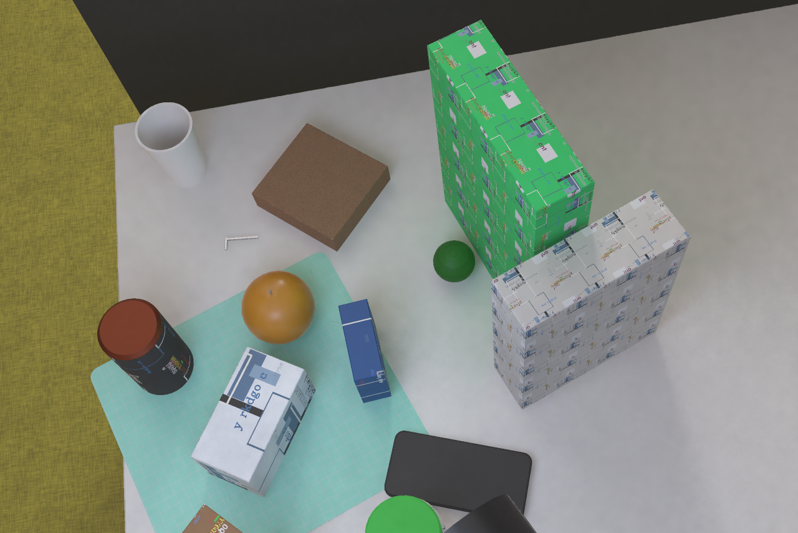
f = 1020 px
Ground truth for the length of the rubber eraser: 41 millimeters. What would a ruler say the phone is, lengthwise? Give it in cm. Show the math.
Depth ≈ 103.3 cm
Edge pixels: (389, 462), (527, 488)
Size in pixels = sqrt((527 - 389)^2 + (488 - 462)^2) = 140 px
Real size = depth * size in pixels / focal length = 103.3 * 140 / 1020 = 14.2 cm
